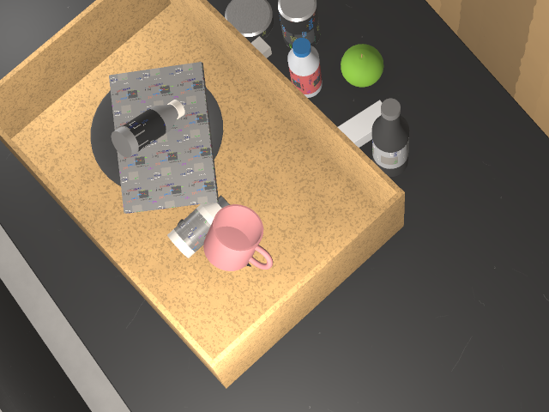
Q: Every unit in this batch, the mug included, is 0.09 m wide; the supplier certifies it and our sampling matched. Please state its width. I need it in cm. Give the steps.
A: True span ≈ 9.0 cm (your figure)
There's nothing to calculate: the width is 9.0 cm.
